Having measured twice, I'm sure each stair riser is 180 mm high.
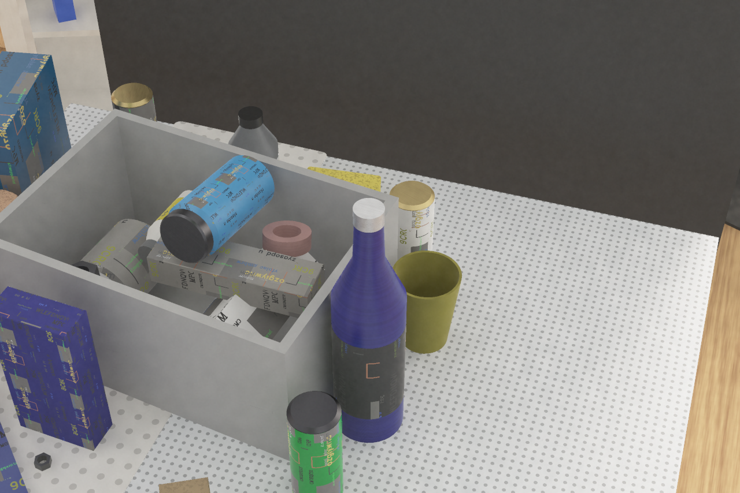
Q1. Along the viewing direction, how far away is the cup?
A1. 1306 mm

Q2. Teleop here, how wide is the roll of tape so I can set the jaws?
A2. 54 mm

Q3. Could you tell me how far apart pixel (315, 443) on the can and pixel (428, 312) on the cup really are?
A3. 244 mm

